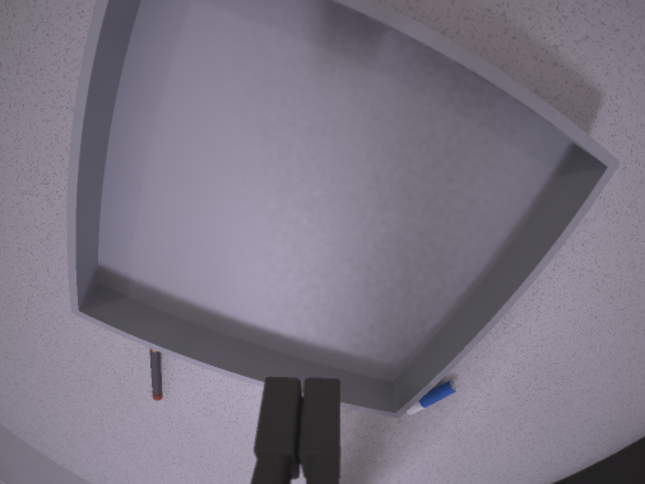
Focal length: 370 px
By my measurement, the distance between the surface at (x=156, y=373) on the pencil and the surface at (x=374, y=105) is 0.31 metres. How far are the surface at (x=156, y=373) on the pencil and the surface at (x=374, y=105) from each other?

0.31 metres

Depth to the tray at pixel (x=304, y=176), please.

That's 0.214 metres.

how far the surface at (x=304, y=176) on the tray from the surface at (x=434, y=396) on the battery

Straight line: 0.251 metres.

